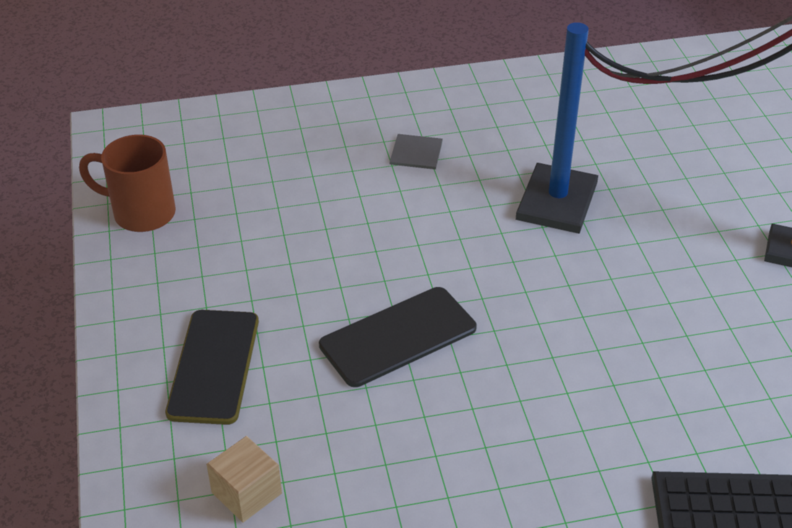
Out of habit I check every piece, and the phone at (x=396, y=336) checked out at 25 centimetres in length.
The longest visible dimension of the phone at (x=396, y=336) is 25 centimetres.
